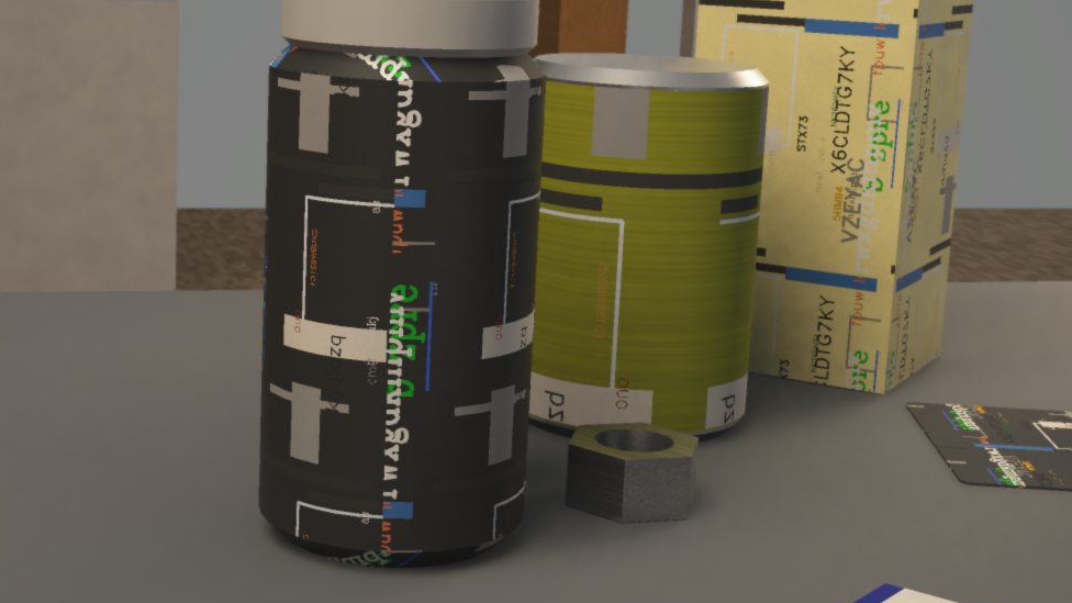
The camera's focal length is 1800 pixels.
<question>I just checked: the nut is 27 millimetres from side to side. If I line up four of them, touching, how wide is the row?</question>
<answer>Going by the figure you gave, it's 108 millimetres.</answer>
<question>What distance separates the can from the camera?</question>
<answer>420 millimetres from the camera.</answer>
